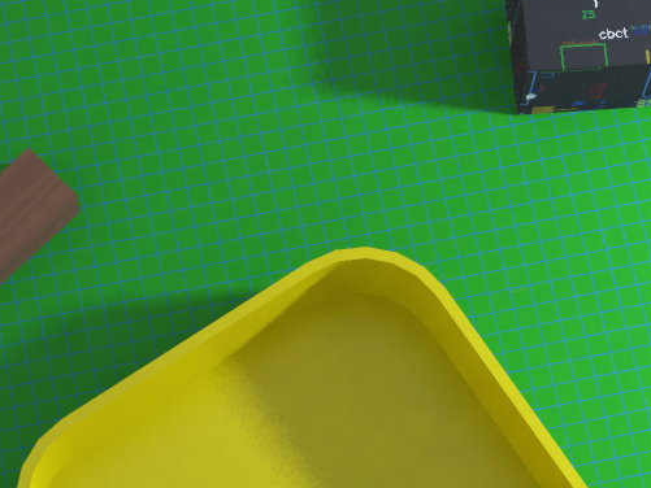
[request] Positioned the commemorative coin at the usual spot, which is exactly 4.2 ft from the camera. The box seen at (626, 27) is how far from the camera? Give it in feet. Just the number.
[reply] 5.5
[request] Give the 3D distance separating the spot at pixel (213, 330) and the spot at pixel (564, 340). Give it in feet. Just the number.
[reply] 0.7
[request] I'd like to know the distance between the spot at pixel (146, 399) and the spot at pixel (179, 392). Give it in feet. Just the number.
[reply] 0.1
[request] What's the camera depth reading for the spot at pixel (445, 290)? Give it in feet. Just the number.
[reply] 5.3
